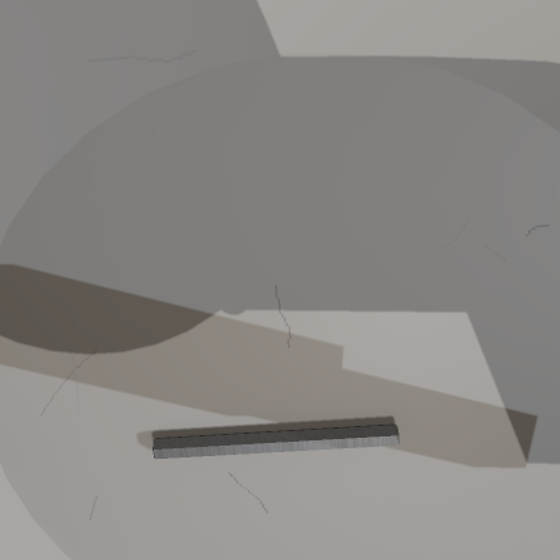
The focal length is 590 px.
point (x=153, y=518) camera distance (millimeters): 117
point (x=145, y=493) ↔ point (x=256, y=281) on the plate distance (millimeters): 50
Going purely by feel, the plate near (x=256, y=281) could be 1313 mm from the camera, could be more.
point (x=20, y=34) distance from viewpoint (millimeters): 81
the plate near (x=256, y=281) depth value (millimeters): 99
